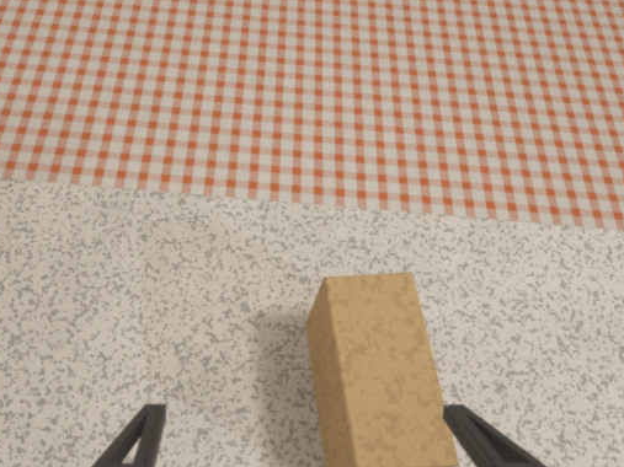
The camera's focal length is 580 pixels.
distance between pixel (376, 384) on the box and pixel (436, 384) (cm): 2.5
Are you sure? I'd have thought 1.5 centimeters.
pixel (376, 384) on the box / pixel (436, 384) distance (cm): 2.5
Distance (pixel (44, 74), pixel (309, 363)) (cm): 117.2
